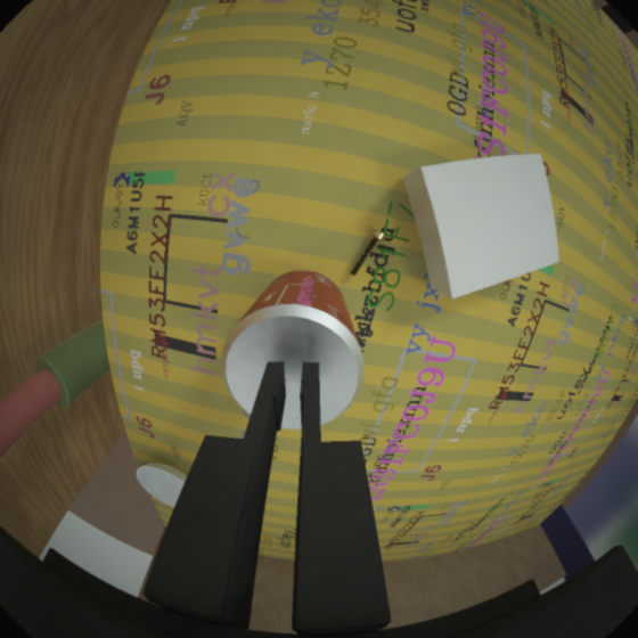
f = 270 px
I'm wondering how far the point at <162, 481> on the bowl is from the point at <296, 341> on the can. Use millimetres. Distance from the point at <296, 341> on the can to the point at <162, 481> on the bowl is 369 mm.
369 mm
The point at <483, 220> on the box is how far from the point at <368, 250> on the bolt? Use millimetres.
88 mm
